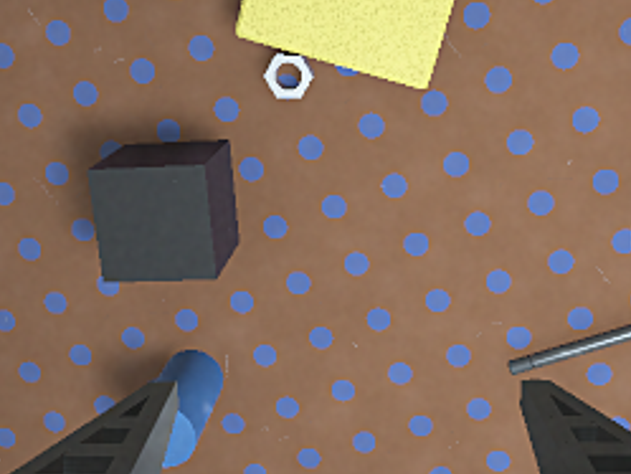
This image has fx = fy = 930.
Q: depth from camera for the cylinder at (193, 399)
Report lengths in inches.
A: About 17.3 inches.
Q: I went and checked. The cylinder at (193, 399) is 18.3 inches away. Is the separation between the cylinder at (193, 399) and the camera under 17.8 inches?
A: No
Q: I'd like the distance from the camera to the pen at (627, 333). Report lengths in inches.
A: 18.4 inches.
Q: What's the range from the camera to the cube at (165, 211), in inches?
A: 16.8 inches.
